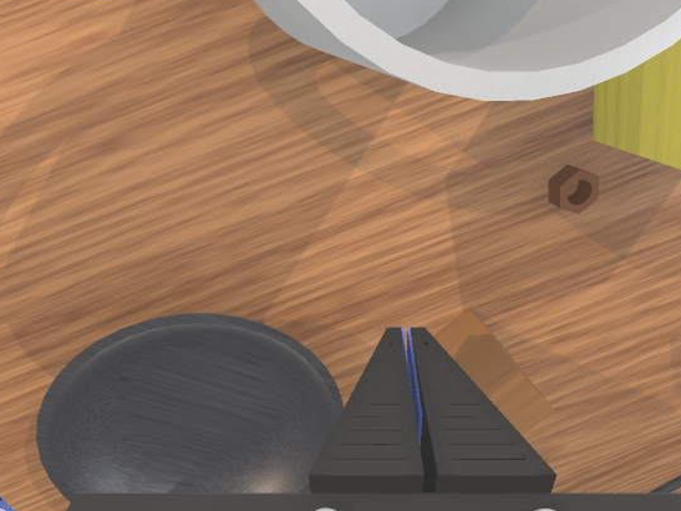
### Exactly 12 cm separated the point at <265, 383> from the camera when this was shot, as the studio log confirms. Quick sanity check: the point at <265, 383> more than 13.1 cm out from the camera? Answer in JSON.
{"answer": false}

